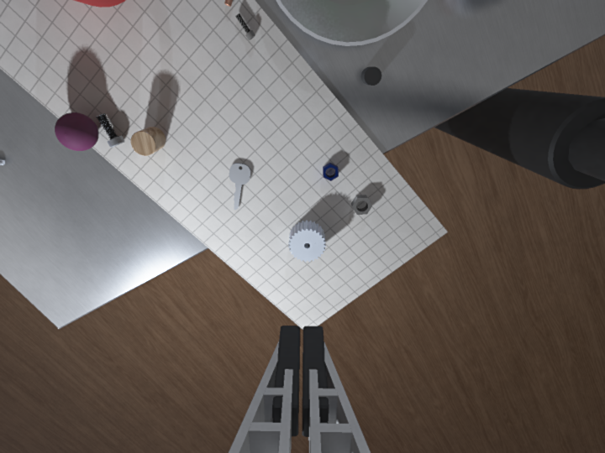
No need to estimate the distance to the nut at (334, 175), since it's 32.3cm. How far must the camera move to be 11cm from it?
21.3cm
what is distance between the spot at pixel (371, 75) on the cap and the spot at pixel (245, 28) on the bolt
10.5cm
